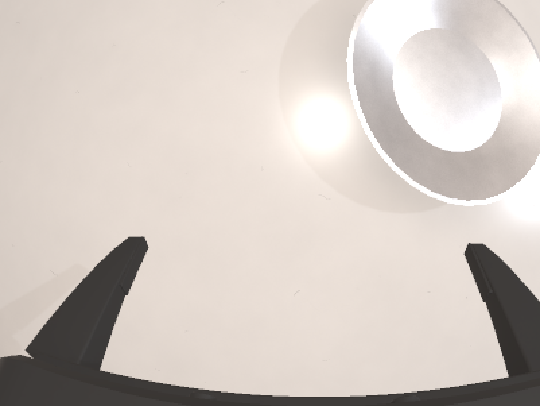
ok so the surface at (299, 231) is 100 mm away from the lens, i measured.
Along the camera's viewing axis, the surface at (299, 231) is 100 mm out.
